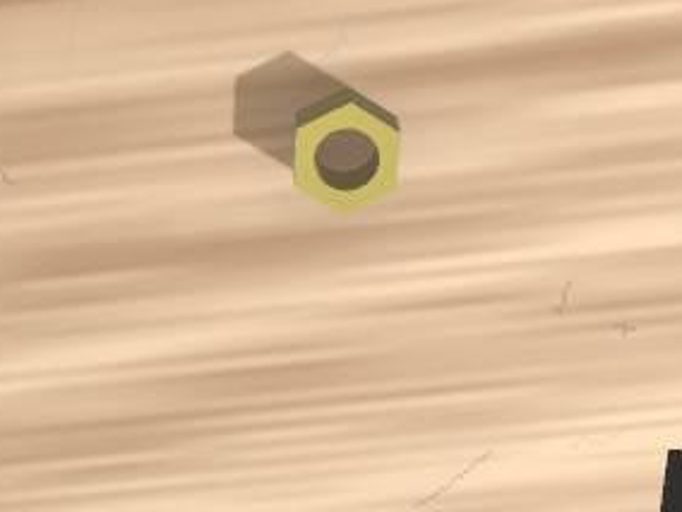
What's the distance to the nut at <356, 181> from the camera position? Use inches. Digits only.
9.3
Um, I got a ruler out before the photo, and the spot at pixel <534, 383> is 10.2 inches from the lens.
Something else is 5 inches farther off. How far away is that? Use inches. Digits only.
15.2
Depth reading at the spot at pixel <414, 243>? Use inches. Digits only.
9.7
